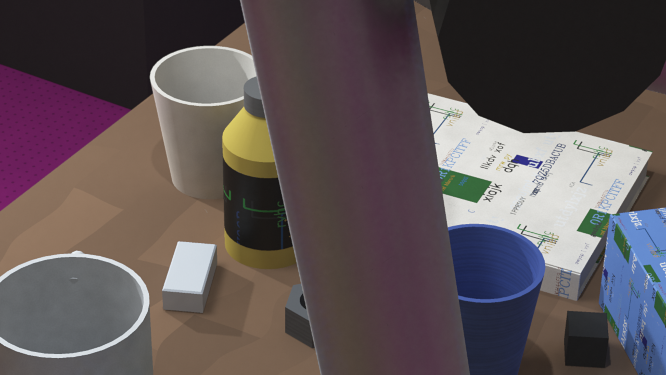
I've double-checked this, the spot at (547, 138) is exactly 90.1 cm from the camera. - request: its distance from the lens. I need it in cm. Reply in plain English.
The camera is separated from the spot at (547, 138) by 90.1 cm.
